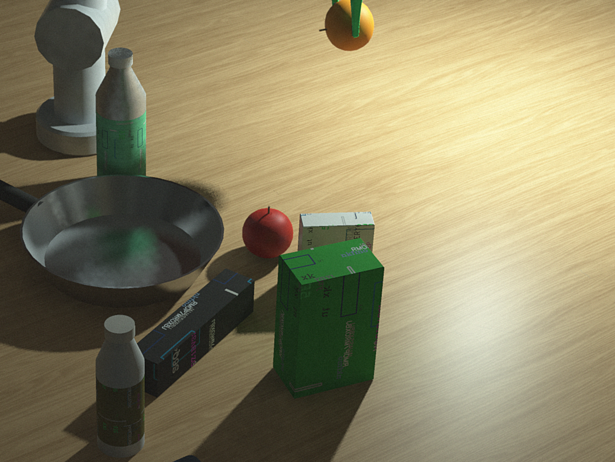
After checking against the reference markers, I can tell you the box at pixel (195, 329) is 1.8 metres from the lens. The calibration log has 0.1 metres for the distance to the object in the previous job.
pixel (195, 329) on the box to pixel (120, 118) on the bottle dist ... 0.35 metres
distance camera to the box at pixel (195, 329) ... 1.8 metres
